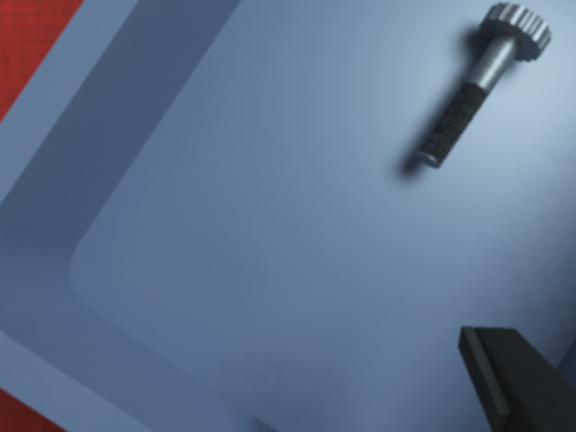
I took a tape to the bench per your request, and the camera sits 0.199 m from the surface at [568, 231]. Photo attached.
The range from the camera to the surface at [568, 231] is 0.199 m.
